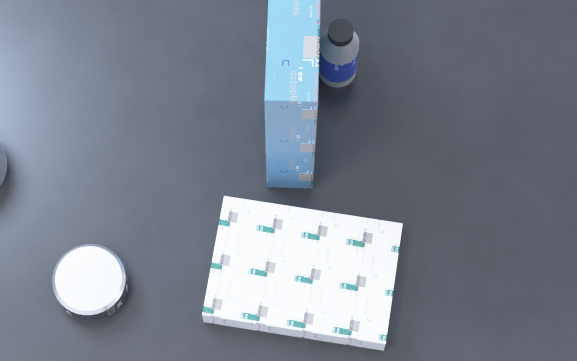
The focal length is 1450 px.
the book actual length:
0.21 m
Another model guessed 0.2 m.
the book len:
0.21 m
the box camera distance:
1.5 m
